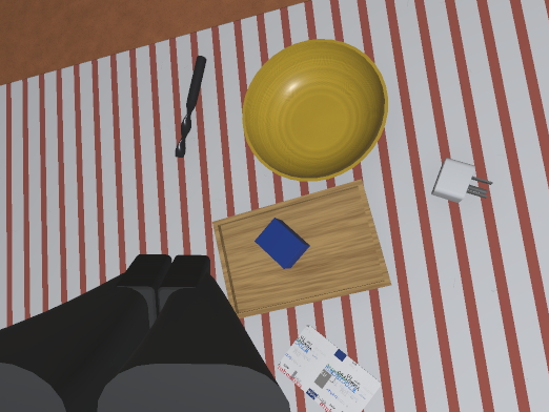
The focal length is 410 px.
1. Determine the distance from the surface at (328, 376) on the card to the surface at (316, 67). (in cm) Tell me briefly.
I'd say 30.6 cm.
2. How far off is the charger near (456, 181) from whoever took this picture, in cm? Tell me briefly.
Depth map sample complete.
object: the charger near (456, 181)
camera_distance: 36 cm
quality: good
Using the given value, 36 cm.
